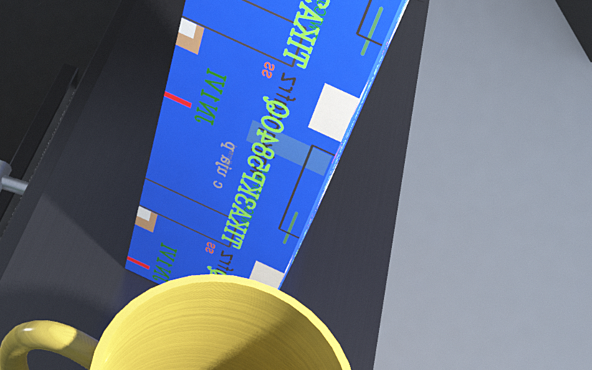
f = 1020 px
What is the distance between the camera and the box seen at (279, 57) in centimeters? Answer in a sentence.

Seen from the camera, the box seen at (279, 57) lies at a depth of 35.4 centimeters.

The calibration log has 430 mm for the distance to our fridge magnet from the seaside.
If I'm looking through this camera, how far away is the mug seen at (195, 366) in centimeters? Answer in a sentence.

The distance between the lens and the mug seen at (195, 366) is 41.5 centimeters.

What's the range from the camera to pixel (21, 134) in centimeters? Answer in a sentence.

The distance from the camera to pixel (21, 134) is 88 centimeters.

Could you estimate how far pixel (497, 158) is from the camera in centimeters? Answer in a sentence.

Pixel (497, 158) has a depth from the camera of 225.9 centimeters.

